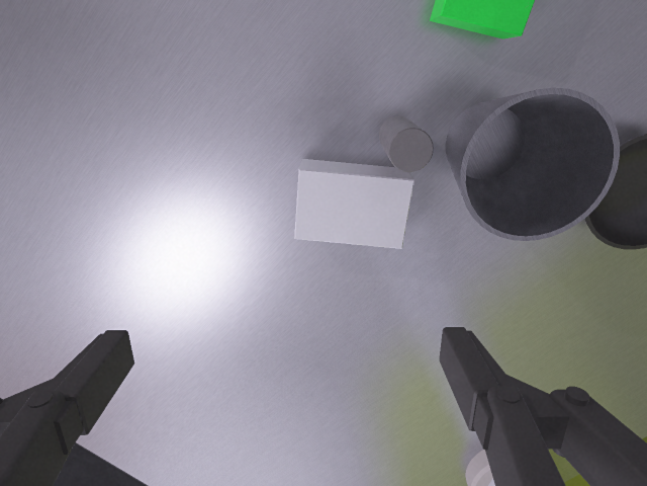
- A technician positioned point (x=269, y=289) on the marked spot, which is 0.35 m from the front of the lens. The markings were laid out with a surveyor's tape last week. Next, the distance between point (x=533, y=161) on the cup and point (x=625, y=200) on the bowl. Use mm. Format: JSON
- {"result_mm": 89}
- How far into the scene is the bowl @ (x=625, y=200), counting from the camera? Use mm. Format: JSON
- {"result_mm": 307}
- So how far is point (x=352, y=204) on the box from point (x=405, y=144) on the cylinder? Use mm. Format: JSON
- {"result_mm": 60}
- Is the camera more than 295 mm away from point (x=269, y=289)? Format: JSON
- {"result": true}
